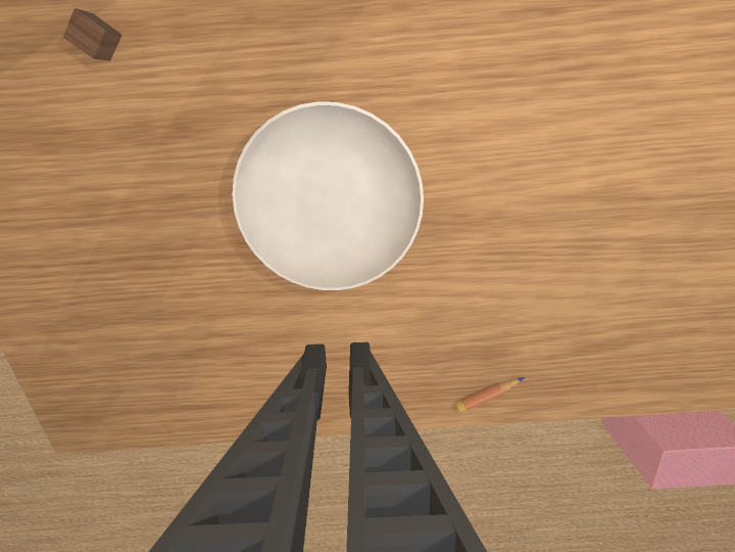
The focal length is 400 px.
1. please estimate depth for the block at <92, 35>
358 millimetres
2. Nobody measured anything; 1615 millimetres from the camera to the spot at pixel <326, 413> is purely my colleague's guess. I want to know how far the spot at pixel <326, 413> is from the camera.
576 millimetres
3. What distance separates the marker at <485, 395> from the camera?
549 millimetres
